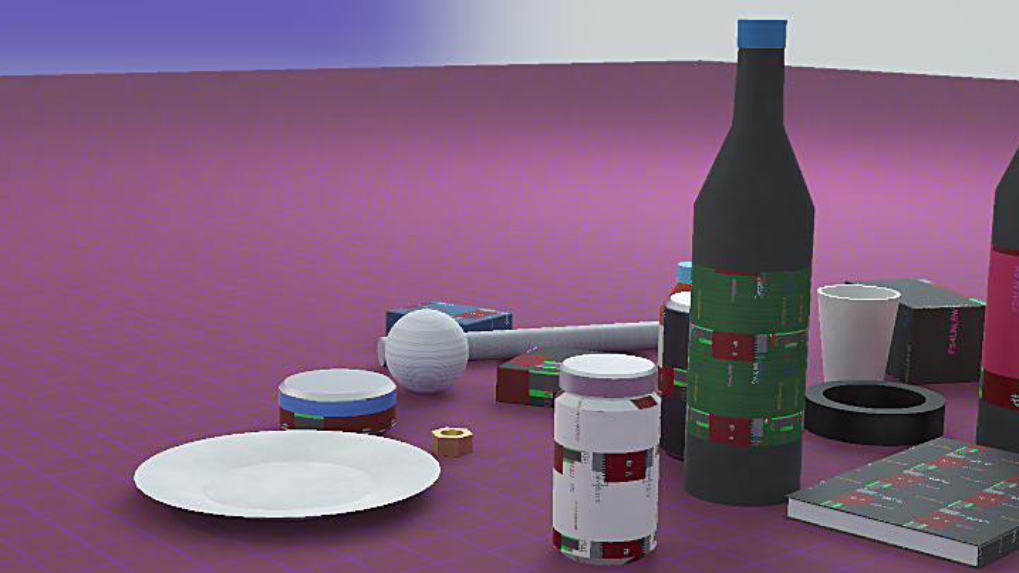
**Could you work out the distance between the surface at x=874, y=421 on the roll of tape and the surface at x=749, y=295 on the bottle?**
22 centimetres

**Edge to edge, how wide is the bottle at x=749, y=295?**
7 centimetres

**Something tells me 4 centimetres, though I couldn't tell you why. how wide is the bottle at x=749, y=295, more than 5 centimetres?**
yes

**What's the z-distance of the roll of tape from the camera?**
119 centimetres

